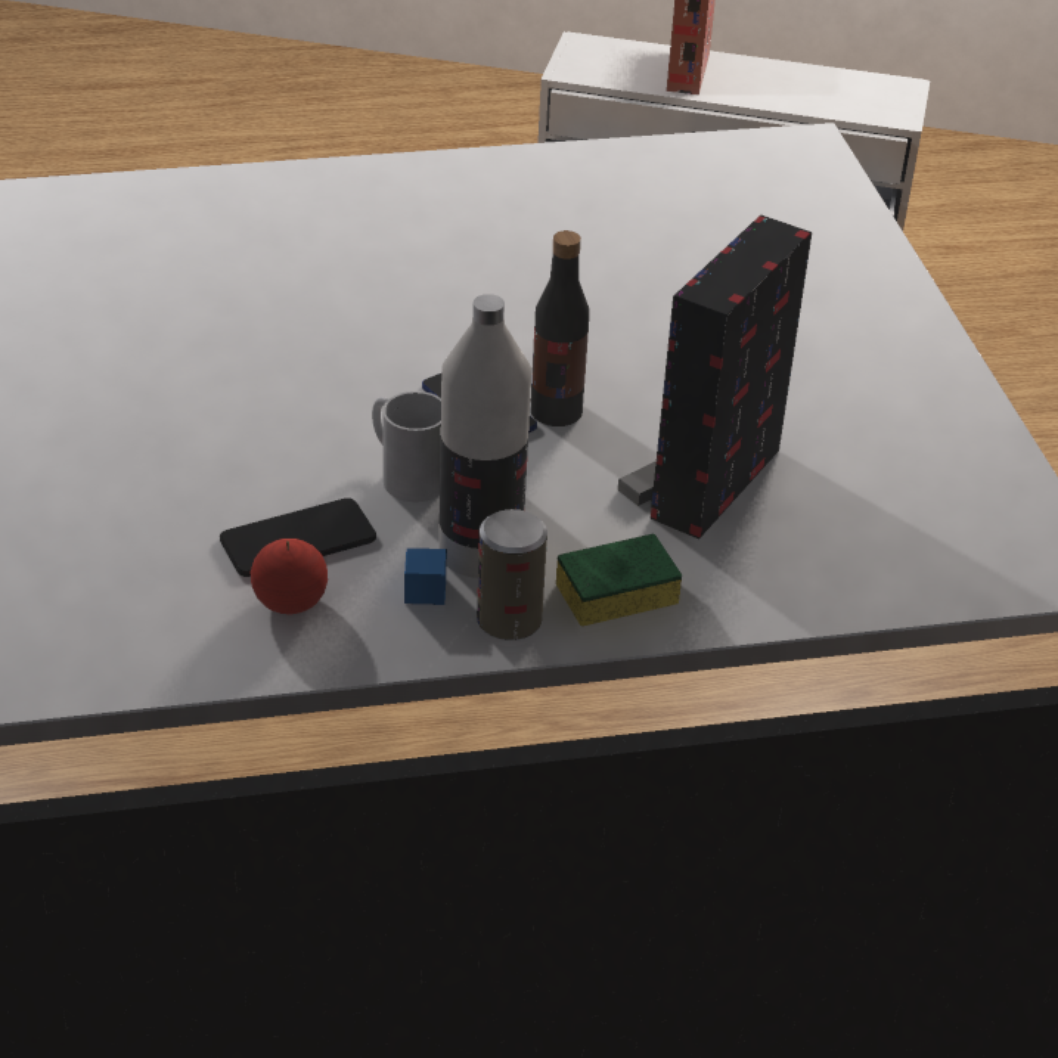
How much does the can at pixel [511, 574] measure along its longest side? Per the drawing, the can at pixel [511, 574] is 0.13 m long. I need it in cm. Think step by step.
True size = 13.0 cm, as given
No estimate is needed, so the answer is 13.0 cm.
